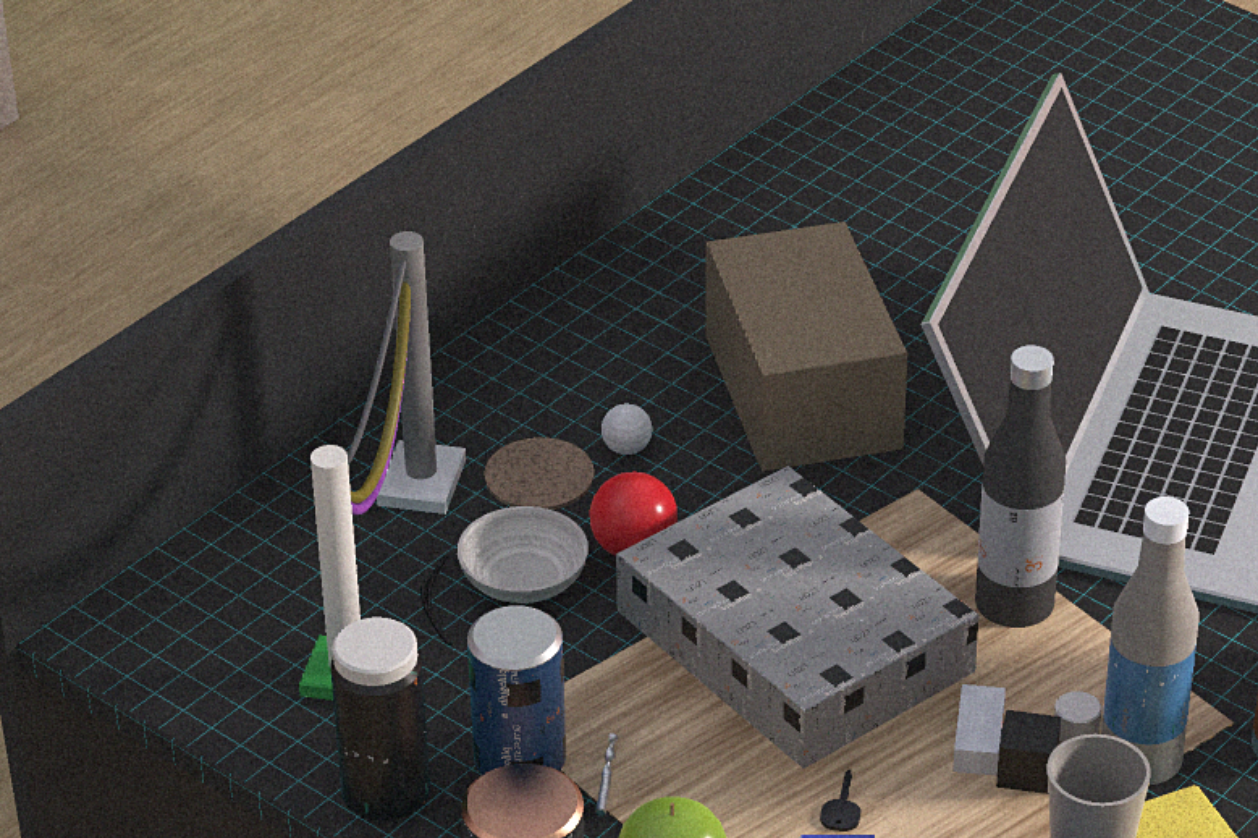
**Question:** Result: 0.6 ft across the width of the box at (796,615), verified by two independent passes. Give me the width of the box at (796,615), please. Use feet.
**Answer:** 0.6 ft

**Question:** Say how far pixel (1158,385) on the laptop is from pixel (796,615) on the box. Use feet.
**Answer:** 1.2 ft

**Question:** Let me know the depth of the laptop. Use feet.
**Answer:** 8 ft

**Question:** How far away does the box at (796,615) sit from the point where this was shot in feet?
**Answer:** 7.2 ft

